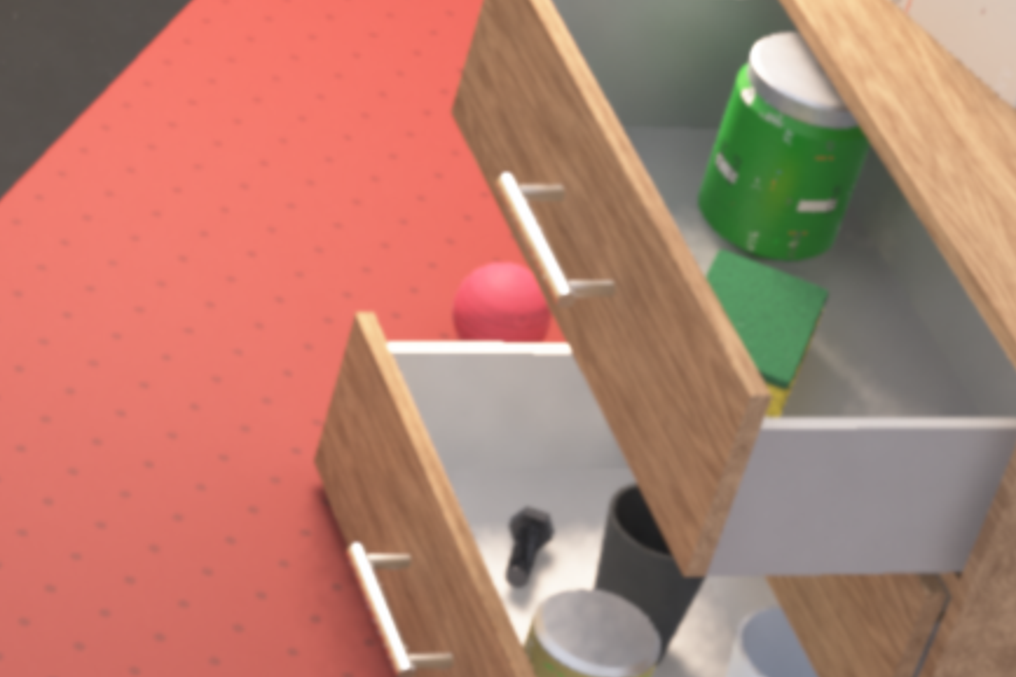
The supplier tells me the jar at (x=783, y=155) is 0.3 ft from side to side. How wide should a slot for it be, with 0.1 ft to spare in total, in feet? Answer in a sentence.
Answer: It works out to 0.4 ft.
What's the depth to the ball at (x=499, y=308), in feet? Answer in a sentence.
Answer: That's 8.9 ft.
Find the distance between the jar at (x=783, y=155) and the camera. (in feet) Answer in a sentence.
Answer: It's 7.6 ft away.
